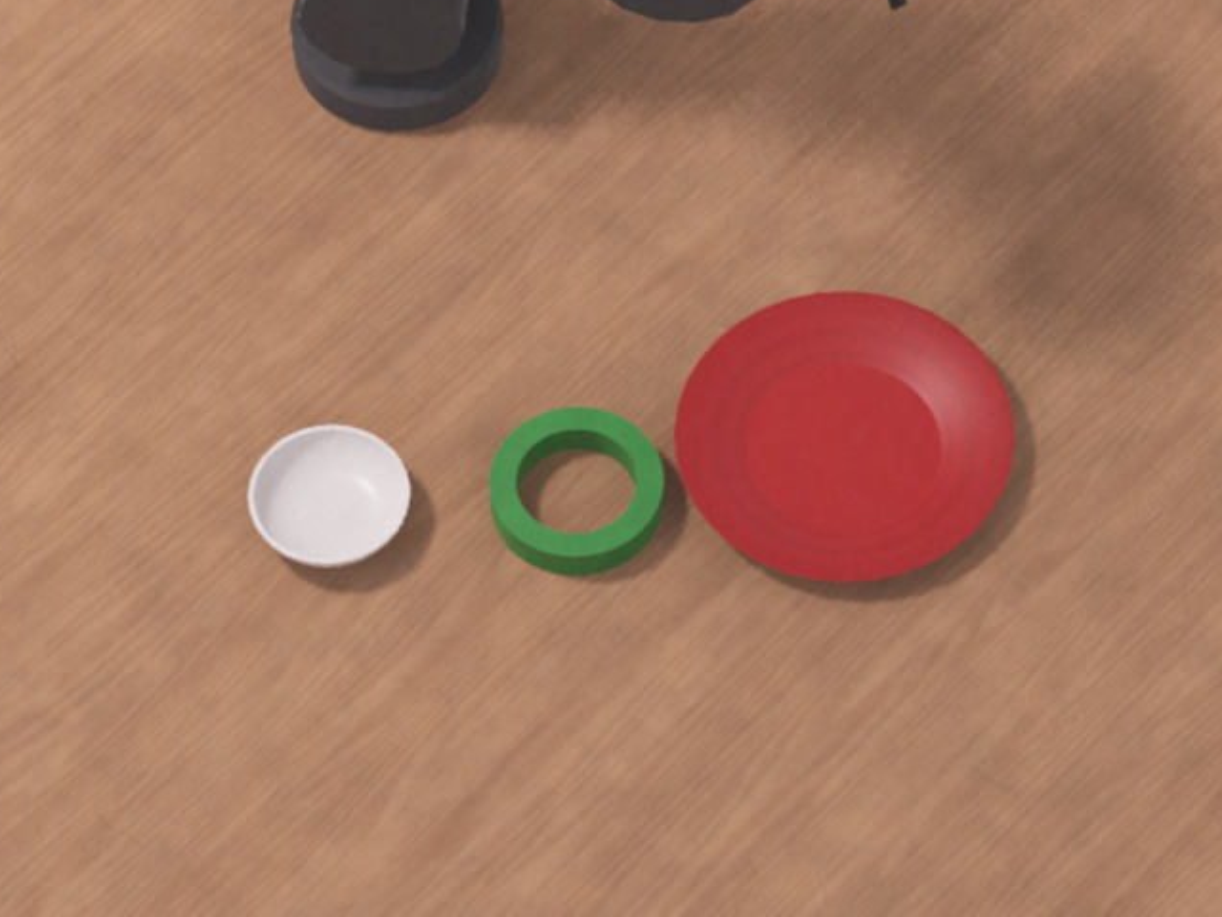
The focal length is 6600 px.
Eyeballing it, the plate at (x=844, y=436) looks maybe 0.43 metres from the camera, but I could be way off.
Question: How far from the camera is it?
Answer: The depth at the plate at (x=844, y=436) is 4.17 metres.

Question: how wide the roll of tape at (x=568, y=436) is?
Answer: The width of the roll of tape at (x=568, y=436) is 0.11 metres.

